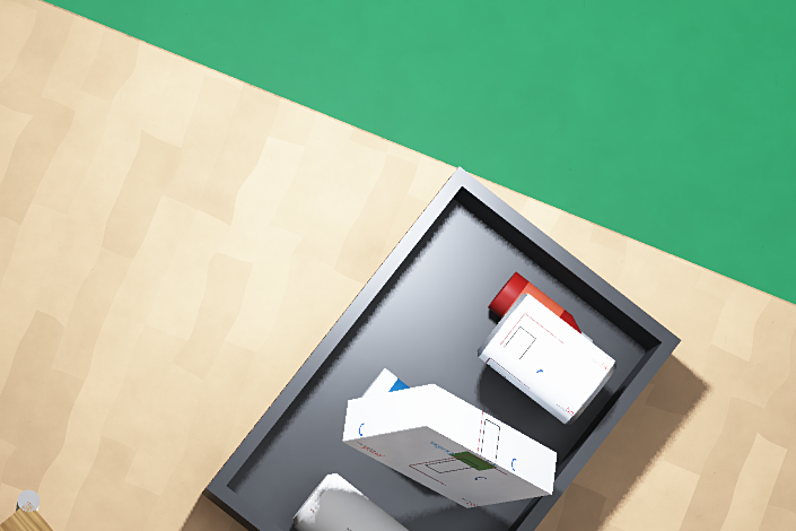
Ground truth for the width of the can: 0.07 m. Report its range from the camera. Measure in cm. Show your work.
Physical size ≈ 7.0 cm, as given
Endpoints: (523, 390), (571, 327)
Apparent size = √((571 - 523)² + (390 - 327)²) = 79 px
Focal length ≈ 3490 px
Distance = focal length × physical size / apparent size = 3490 × 7.0 / 79 = 309.2 cm
